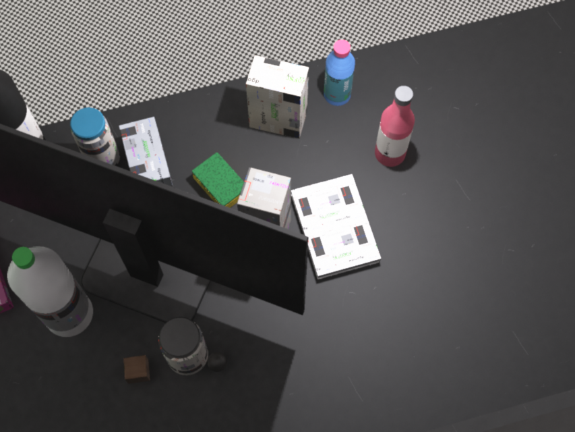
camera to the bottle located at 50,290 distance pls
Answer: About 1.4 m.
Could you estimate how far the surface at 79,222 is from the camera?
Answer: Maybe 1.6 m.
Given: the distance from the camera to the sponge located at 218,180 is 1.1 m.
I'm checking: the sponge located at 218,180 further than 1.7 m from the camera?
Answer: no
